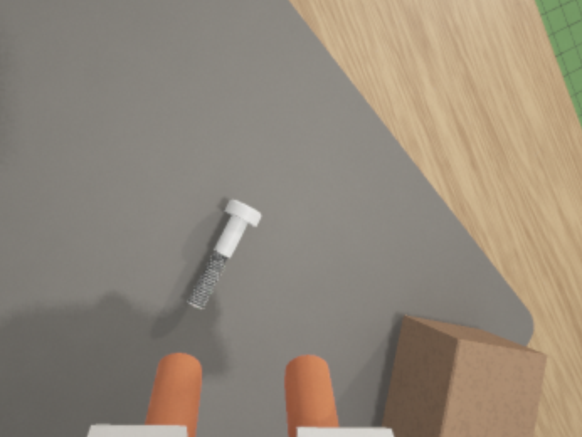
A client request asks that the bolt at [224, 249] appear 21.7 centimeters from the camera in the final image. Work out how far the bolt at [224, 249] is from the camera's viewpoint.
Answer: about 19.6 centimeters
